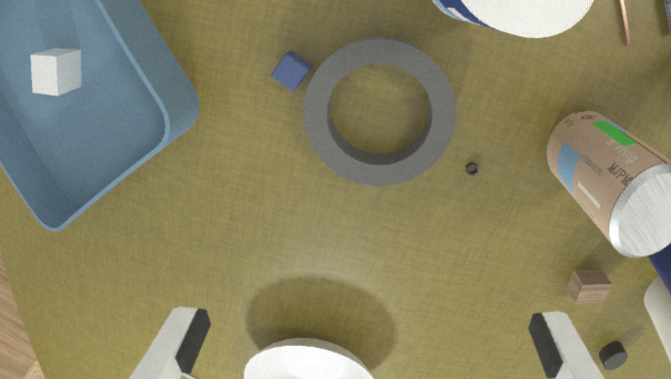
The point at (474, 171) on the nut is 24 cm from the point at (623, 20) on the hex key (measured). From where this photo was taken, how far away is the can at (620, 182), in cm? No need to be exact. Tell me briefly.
26 cm.
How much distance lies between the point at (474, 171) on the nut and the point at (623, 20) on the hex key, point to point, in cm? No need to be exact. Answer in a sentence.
I get 24 cm.
